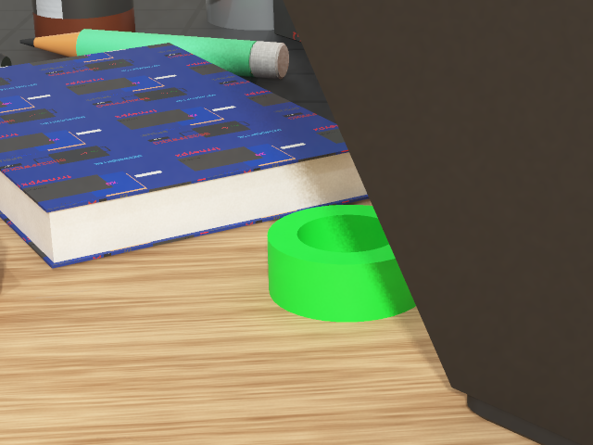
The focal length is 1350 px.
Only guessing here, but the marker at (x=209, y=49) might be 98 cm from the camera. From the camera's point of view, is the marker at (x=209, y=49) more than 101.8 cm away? no
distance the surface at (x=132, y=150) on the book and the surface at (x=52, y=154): 2.9 cm
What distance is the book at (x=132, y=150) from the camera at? 49.8 cm
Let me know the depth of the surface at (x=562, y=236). 26.8 cm
